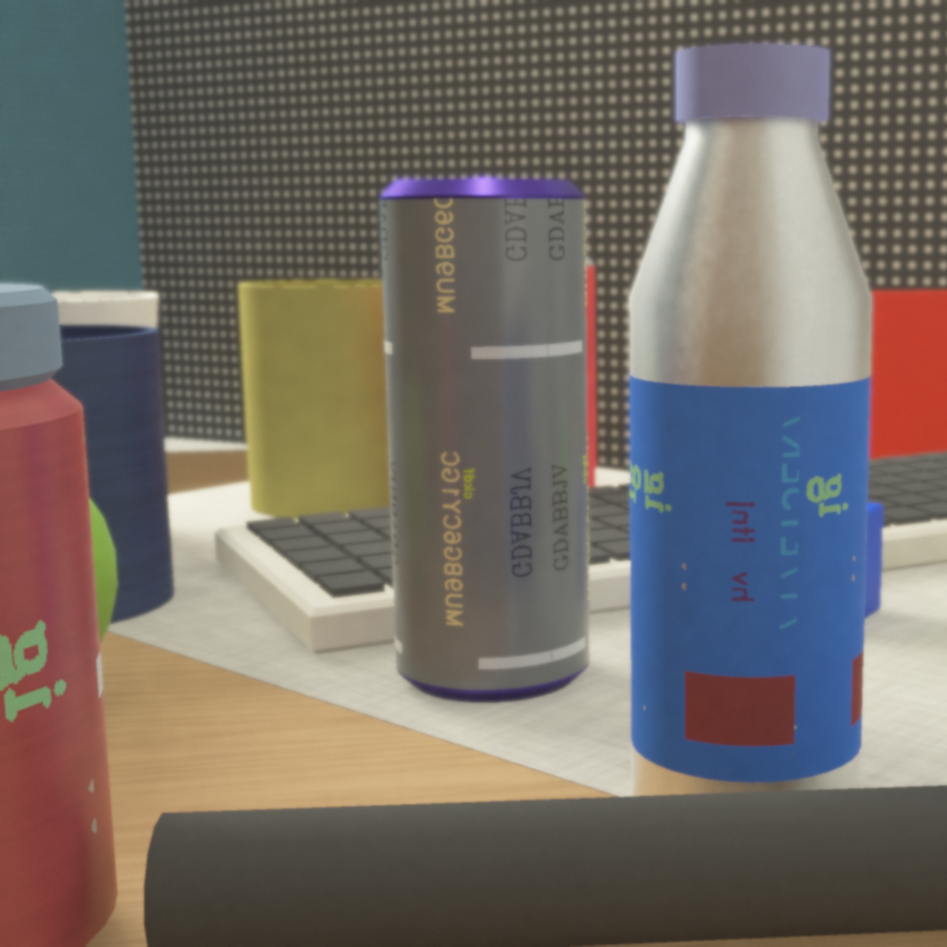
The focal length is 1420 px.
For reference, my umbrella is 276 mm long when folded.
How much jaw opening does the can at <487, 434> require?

52 mm

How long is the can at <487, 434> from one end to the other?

It's about 132 mm long.

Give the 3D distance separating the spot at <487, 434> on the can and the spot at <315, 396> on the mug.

That's roughly 257 mm.

